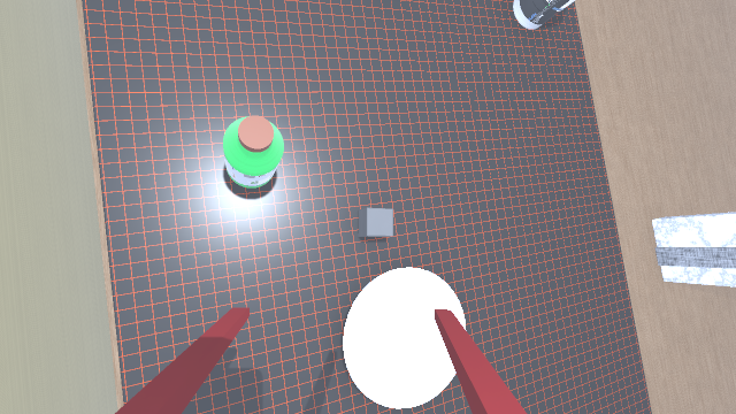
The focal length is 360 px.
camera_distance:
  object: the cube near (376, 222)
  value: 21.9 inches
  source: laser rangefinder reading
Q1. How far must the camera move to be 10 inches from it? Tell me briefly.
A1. Going by the figure you gave, it's 11.9 inches.

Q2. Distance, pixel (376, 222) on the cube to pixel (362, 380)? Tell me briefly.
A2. 9.5 inches

